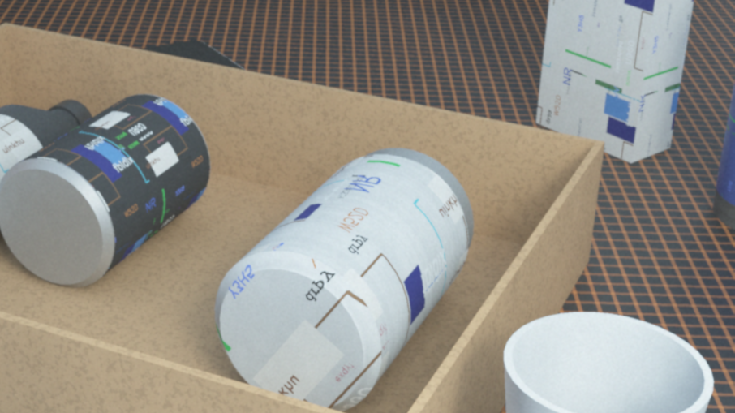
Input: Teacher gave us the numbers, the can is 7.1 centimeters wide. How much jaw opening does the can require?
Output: 7.1 centimeters
